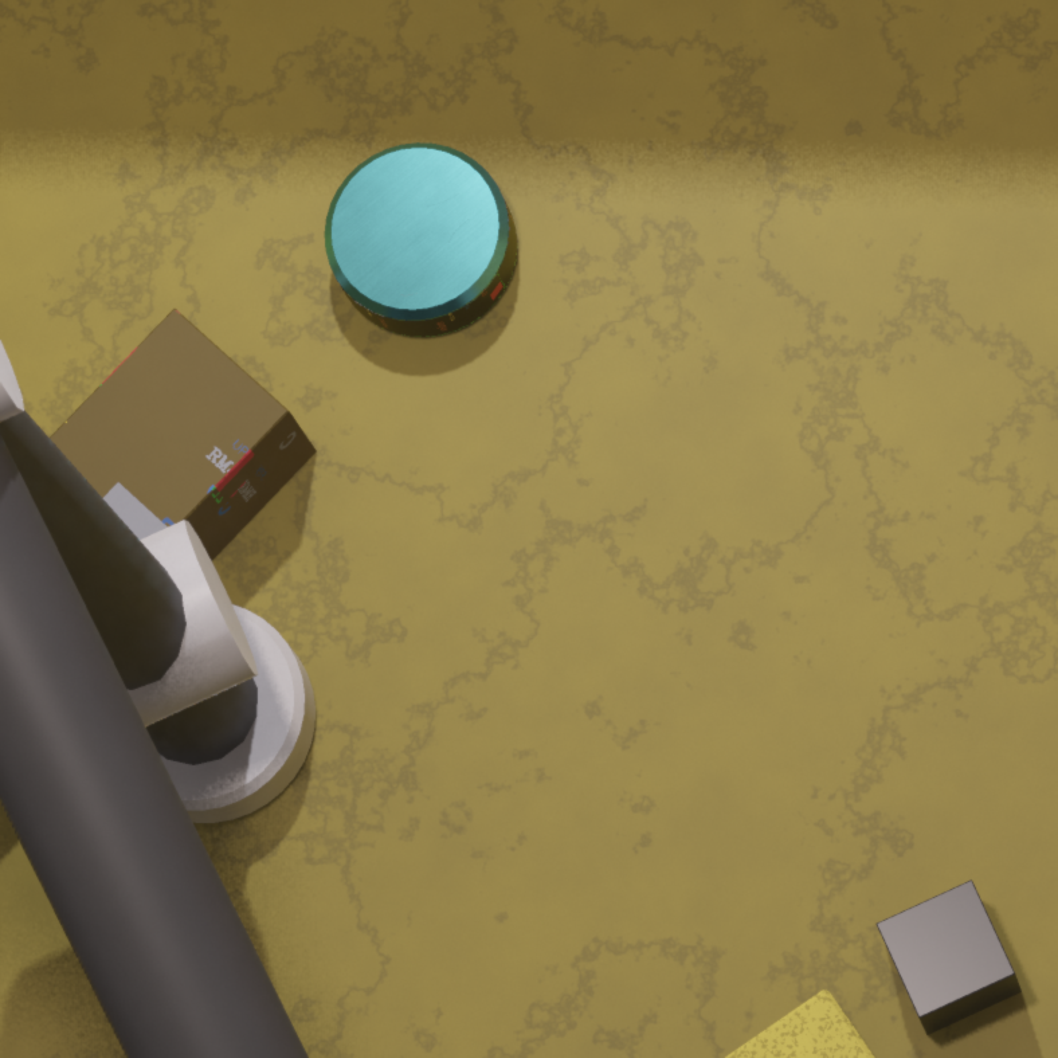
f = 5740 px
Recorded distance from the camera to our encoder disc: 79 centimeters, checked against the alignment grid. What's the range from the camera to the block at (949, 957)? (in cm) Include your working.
True size ≈ 4.6 cm
Endpoints: (901, 979), (996, 935)
Apparent size = √((996 - 901)² + (979 - 935)²) = 105 px
Distance from the camera = focal length · true size / apparent size = 5740 · 4.6 / 105 = 251.5 cm
